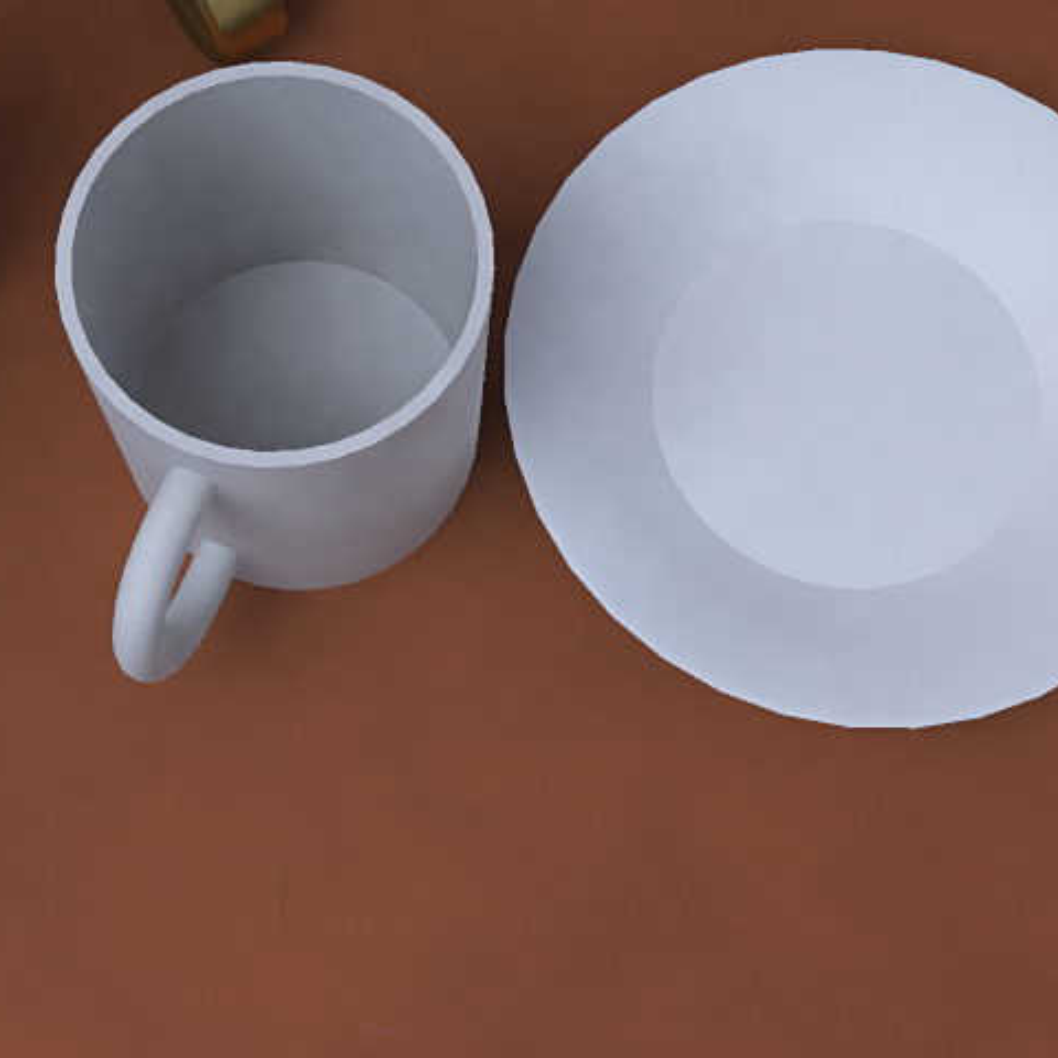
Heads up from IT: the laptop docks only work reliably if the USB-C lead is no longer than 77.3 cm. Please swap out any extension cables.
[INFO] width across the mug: 7.5 cm
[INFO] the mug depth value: 45.9 cm
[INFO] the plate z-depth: 45.6 cm
